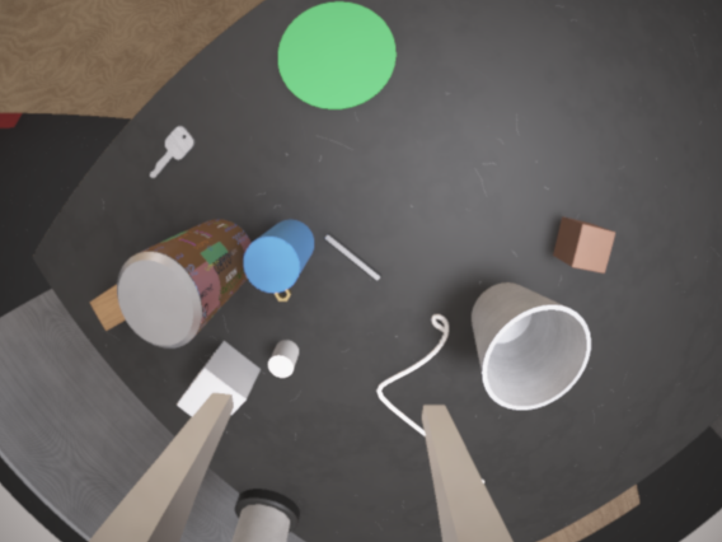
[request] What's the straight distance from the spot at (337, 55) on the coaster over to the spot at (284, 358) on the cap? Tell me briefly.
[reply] Just about 0.263 m.
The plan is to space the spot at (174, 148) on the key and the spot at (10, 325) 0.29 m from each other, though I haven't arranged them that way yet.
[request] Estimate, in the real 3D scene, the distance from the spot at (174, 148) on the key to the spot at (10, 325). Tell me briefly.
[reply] Around 0.442 m.
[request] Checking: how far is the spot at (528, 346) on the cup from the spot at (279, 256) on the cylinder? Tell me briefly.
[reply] Around 0.238 m.
